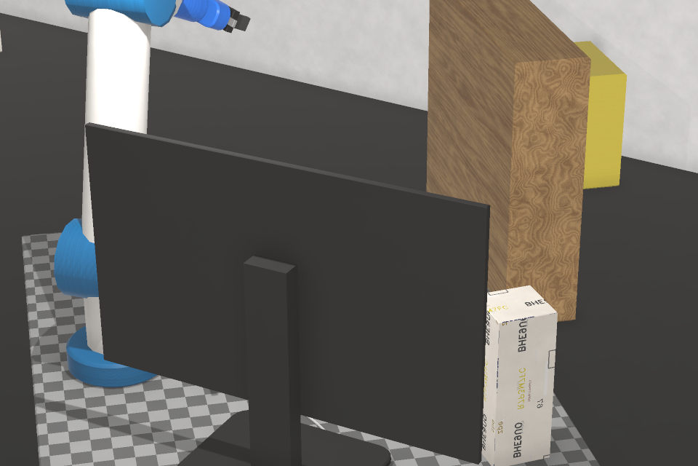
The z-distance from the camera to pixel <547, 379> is 1.92 meters.
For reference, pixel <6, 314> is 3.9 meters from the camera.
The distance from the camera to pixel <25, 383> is 3.61 meters.
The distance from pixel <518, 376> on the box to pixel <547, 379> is 0.04 meters.
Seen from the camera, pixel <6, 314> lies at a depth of 3.9 meters.
